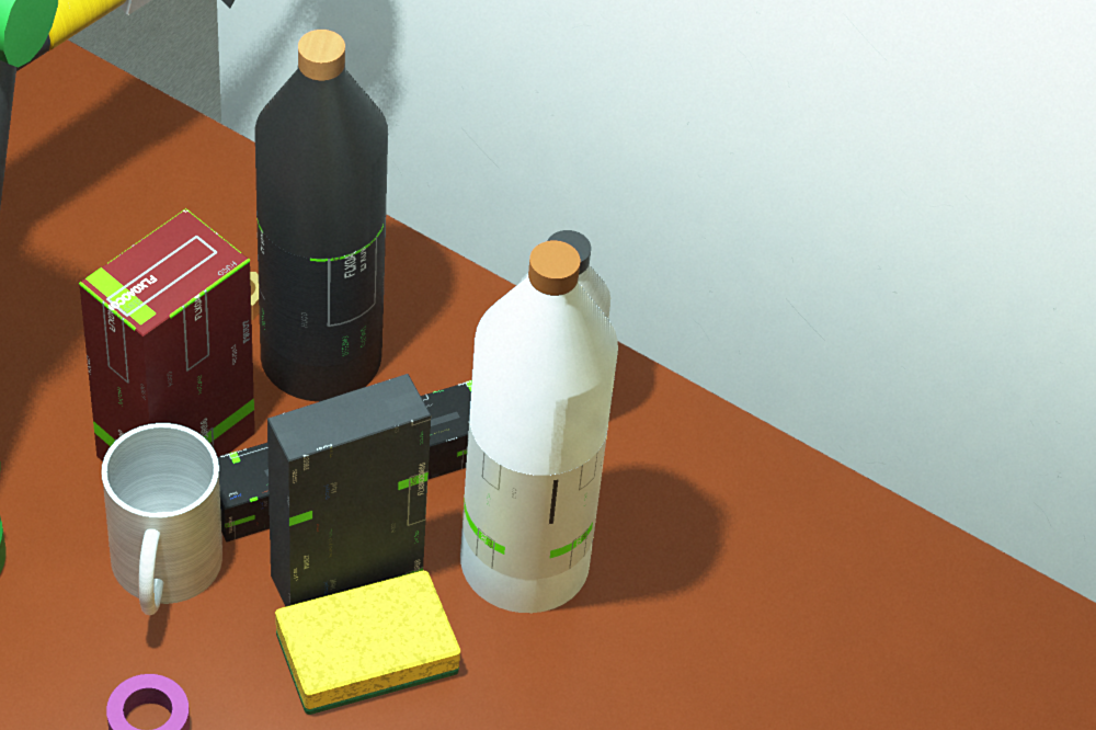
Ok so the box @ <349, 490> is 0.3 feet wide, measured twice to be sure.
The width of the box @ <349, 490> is 0.3 feet.
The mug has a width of 0.2 feet.
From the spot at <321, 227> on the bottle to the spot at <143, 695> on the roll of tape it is 0.9 feet.
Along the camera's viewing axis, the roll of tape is 5.2 feet out.
